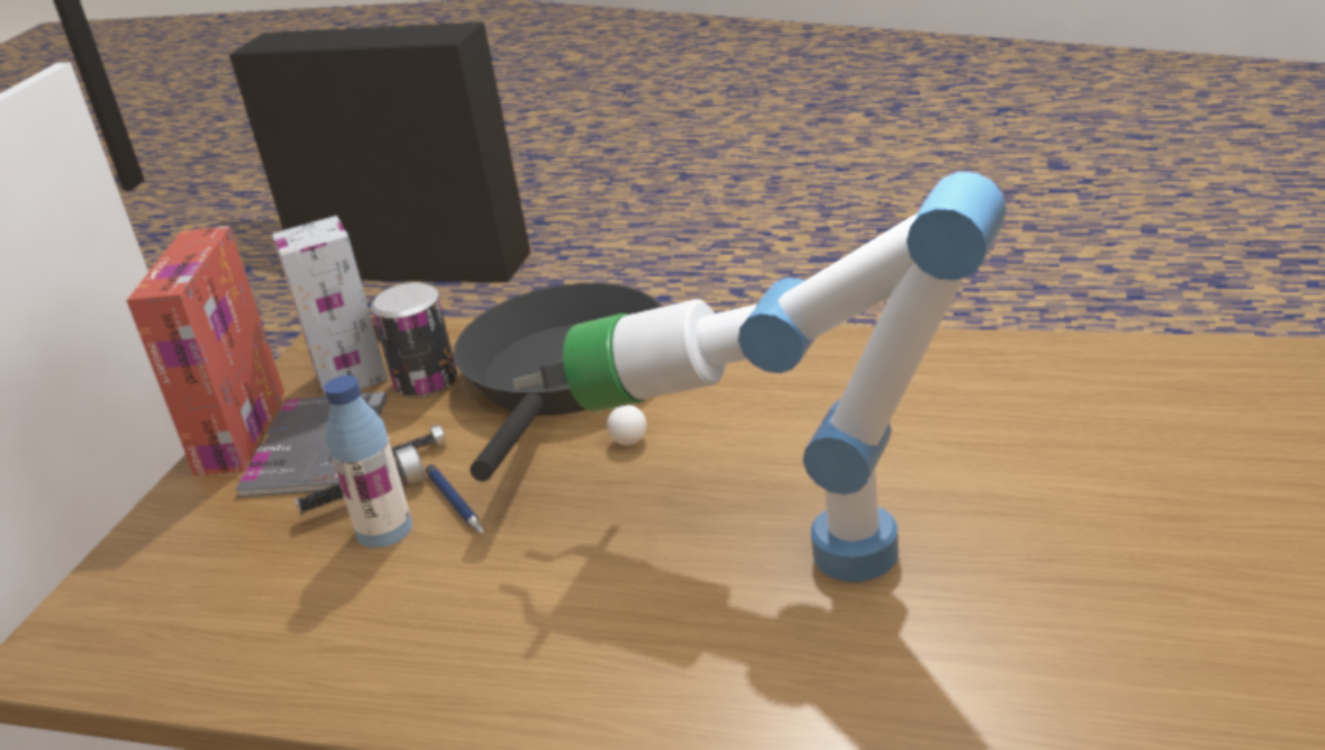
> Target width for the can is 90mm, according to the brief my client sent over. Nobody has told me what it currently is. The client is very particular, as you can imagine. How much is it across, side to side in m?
0.07
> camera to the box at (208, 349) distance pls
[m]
1.35
